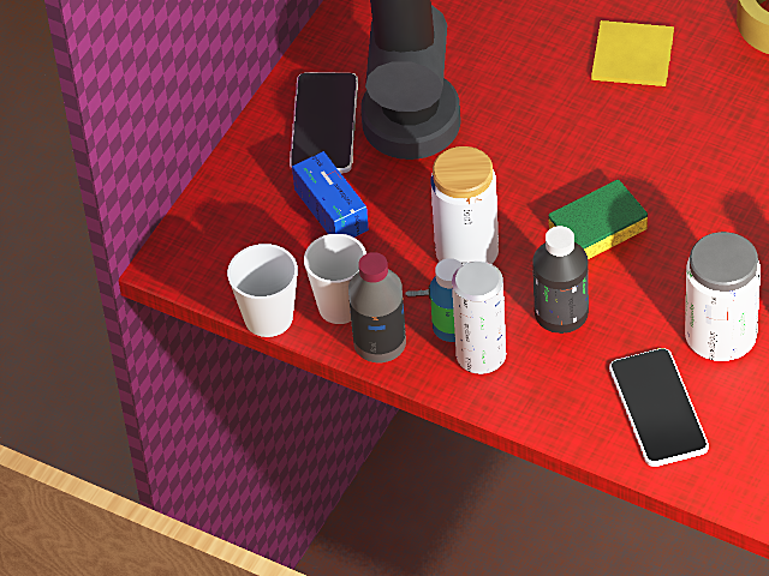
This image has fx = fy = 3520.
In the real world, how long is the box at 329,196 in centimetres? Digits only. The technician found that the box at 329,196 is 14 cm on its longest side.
14
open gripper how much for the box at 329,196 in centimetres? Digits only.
7
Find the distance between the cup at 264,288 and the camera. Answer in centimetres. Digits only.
518
